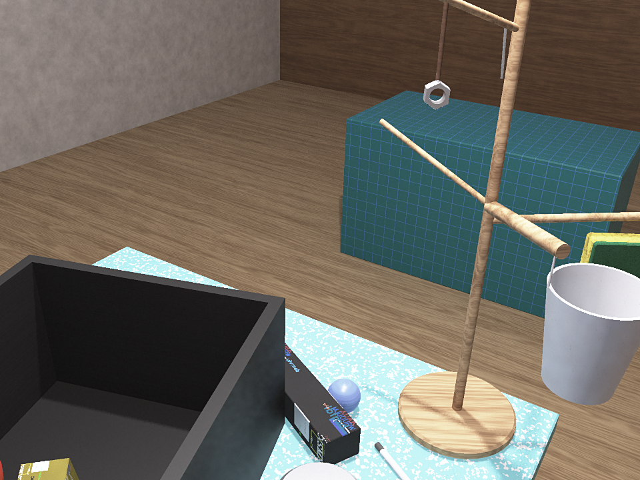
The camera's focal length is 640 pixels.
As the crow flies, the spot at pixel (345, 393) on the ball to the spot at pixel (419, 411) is 9 cm.
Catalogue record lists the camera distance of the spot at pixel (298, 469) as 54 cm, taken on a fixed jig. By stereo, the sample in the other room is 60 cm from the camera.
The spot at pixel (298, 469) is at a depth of 54 cm.
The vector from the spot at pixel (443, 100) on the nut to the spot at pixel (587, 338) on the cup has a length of 23 cm.
